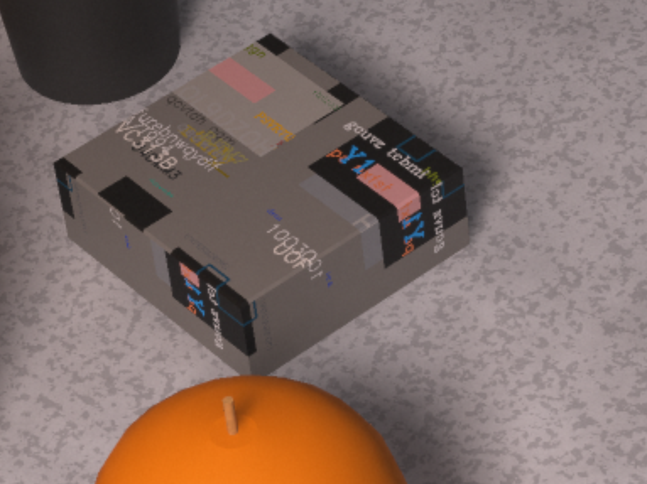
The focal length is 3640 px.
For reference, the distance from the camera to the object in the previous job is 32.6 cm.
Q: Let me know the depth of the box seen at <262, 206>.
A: 95.9 cm.
